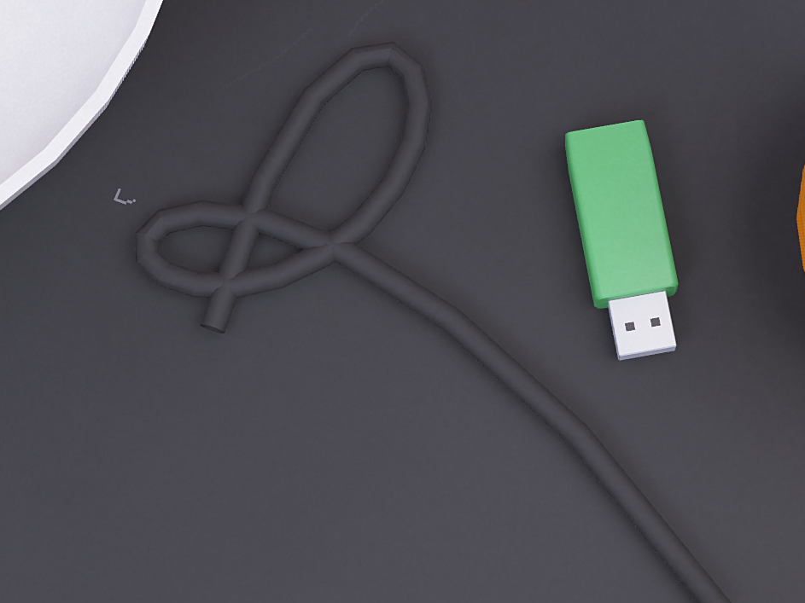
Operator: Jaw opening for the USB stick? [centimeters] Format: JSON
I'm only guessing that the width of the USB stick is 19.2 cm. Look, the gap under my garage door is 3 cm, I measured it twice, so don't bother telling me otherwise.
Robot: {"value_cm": 1.8}
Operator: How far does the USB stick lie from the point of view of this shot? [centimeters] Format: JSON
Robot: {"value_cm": 43.5}
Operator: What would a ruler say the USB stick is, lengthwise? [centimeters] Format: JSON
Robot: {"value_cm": 4.9}
